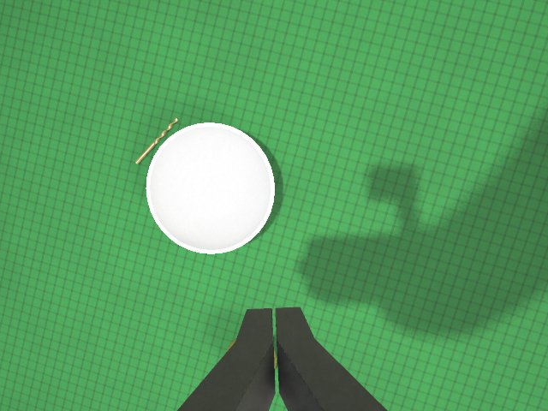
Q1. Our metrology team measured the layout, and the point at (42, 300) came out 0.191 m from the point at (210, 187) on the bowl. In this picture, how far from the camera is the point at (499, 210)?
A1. 0.341 m

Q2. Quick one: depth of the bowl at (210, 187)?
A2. 0.357 m

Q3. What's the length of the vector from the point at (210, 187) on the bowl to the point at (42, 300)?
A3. 0.191 m

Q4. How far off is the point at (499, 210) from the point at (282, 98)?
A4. 0.197 m

